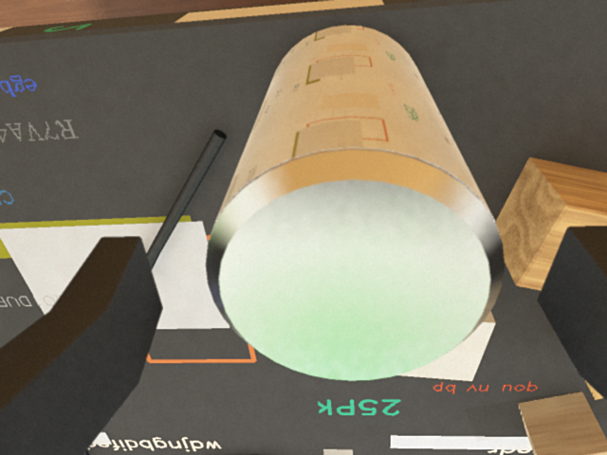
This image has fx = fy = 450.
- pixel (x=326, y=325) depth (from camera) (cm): 10
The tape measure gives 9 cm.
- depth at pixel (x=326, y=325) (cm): 9
